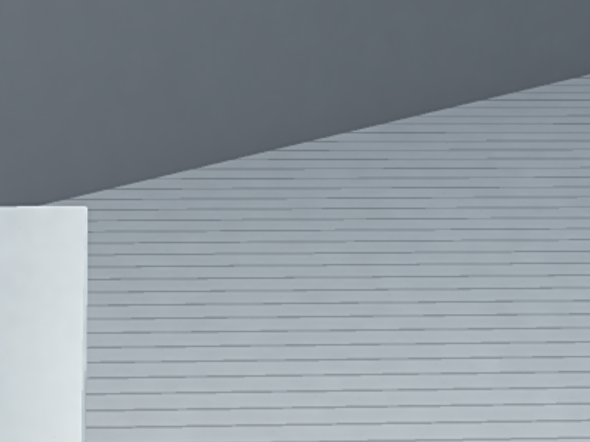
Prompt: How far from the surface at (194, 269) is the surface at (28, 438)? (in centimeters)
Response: They're about 241 cm apart.

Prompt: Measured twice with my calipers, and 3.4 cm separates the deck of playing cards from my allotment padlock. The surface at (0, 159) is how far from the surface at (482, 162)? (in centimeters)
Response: I get 98 cm.

